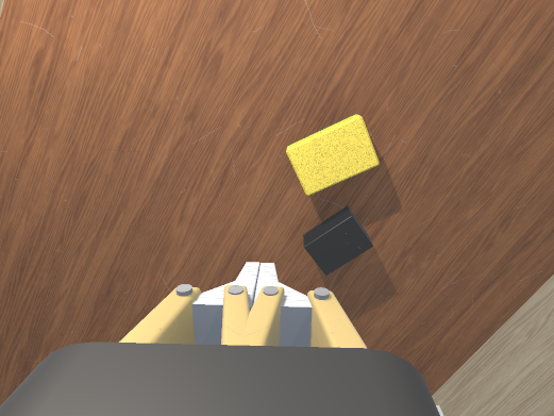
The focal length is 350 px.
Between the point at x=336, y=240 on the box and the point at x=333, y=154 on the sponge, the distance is 0.102 metres.
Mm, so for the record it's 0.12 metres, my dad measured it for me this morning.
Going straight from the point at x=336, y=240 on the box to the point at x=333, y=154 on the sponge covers 0.12 metres.
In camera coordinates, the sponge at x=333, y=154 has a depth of 0.461 metres.
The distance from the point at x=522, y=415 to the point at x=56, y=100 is 2.554 metres.
